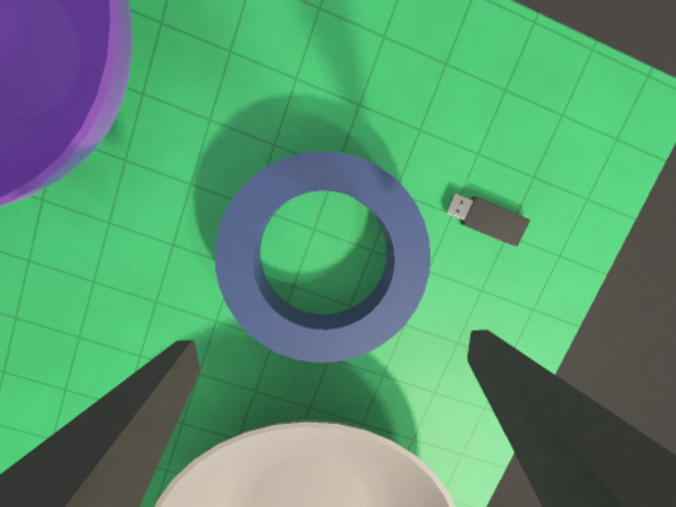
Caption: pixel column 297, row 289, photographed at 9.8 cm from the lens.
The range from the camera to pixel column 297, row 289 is 9.8 cm.
